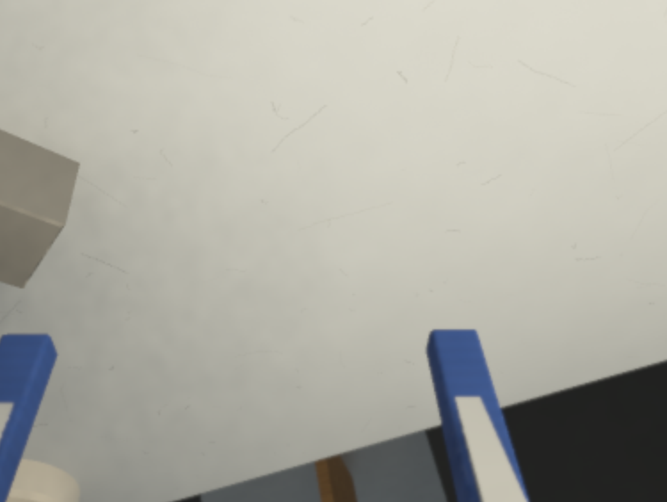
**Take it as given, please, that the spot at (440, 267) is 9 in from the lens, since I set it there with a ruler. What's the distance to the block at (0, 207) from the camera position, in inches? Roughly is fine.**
roughly 6 in

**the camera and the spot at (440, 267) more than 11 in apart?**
no

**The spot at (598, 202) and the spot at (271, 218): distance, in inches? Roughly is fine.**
roughly 5 in

